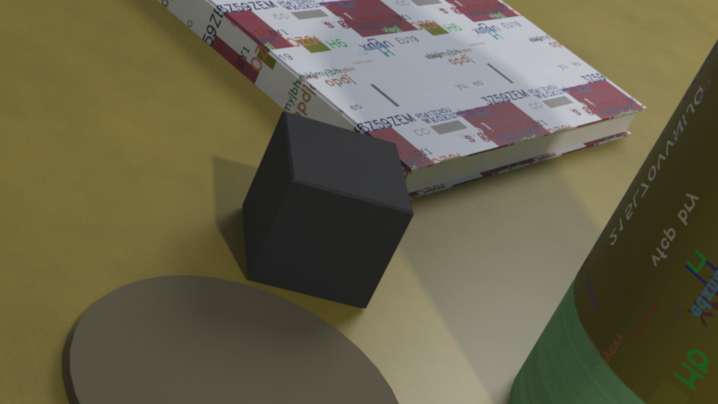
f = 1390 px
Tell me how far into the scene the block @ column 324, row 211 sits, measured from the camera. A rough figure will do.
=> 38 cm
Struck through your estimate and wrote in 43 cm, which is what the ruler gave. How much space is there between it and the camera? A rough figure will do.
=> 43 cm
